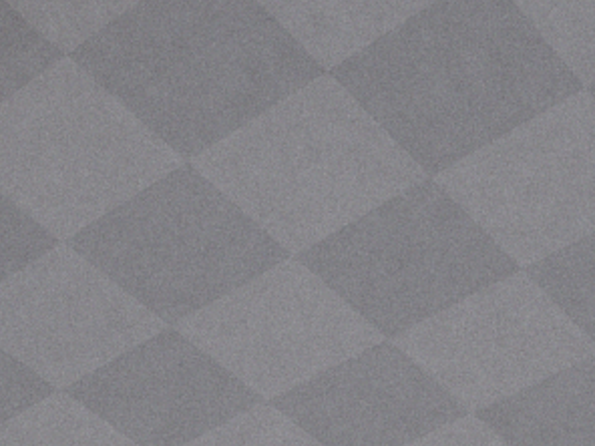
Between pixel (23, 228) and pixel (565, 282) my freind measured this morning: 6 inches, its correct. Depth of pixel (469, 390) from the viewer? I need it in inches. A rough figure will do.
17 inches.

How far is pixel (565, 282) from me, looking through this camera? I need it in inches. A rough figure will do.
15 inches.

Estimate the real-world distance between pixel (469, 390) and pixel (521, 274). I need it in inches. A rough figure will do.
2 inches.

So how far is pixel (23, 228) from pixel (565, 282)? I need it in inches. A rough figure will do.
6 inches.

